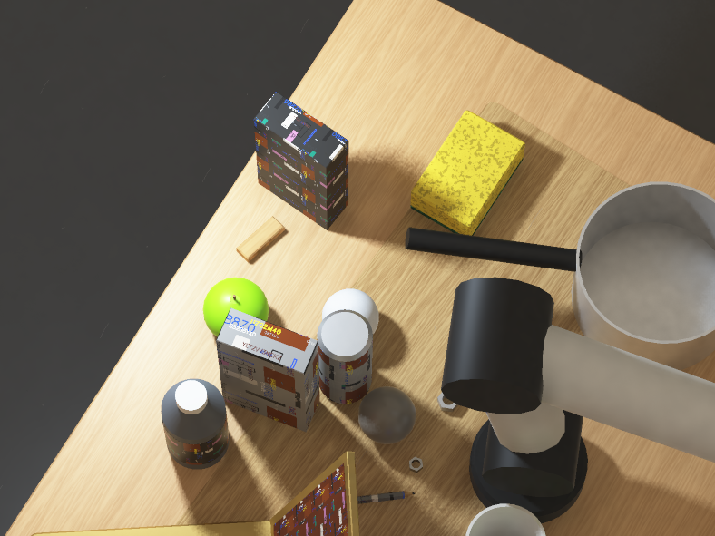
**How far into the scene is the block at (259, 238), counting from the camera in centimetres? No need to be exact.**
Somewhere near 288 centimeters.

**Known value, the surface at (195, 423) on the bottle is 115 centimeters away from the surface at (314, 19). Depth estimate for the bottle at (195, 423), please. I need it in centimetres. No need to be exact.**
270 centimeters.

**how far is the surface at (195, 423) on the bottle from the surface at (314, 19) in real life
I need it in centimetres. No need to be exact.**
115 centimeters, as you mentioned.

